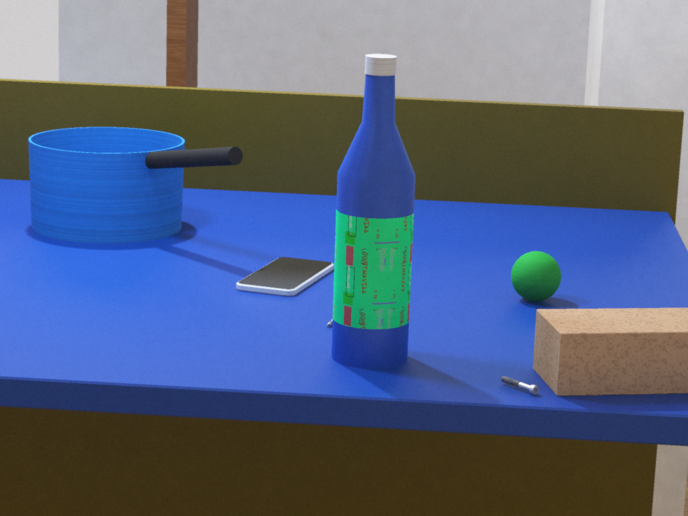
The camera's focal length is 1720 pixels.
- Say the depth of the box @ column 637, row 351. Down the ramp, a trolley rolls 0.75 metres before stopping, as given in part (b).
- 1.62 metres.
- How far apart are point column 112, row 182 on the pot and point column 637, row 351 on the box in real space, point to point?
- 0.79 metres.
